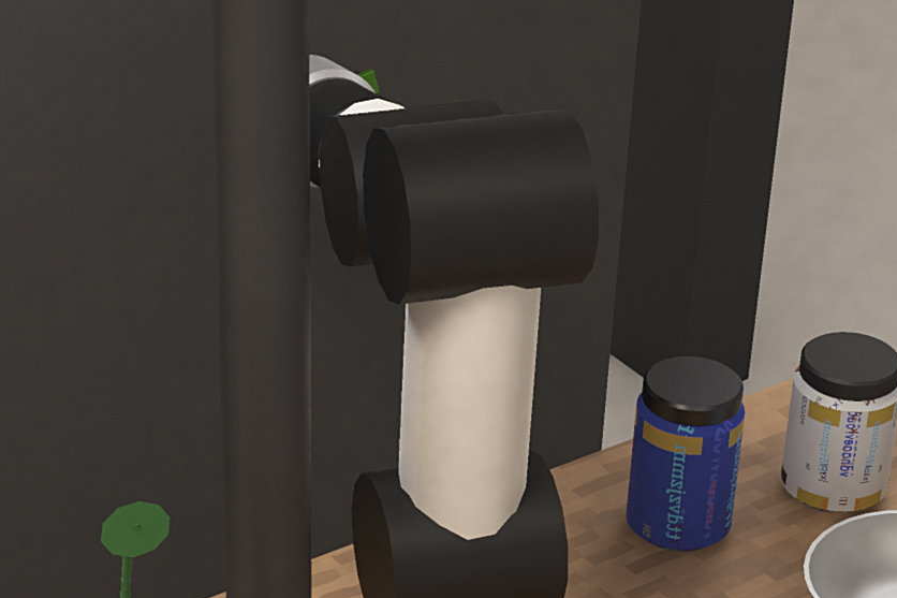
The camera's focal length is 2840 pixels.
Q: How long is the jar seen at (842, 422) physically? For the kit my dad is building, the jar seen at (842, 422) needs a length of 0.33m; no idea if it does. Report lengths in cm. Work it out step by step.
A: Distance ≈ 187.8 cm
Endpoints: (829, 512), (855, 333)
Apparent size = √((855 − 829)² + (512 − 333)²) = 181 px
Physical size = distance × apparent size / focal length = 187.8 × 181 / 2840 = 12.0 cm
